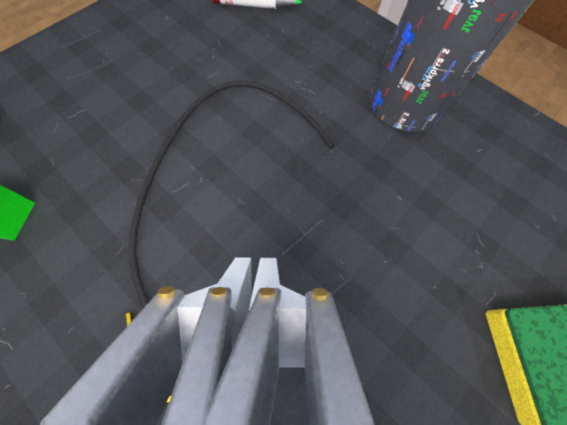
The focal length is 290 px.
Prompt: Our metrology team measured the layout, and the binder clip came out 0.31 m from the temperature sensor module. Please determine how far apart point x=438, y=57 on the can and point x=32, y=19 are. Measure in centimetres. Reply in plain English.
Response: Close to 220.6 centimeters.

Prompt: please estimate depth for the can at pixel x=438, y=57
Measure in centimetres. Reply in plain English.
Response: Maybe 18.4 centimeters.

